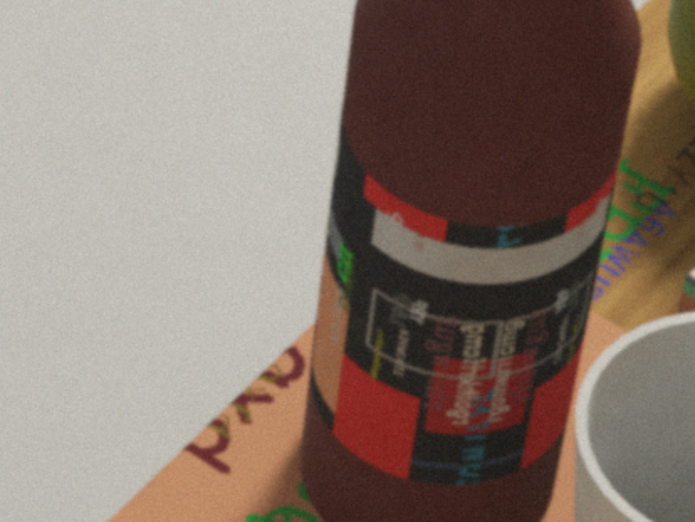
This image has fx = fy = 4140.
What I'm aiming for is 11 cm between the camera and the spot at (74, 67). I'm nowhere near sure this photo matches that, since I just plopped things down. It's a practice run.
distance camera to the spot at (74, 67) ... 217 cm.
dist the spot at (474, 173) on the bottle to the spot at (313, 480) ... 16 cm.
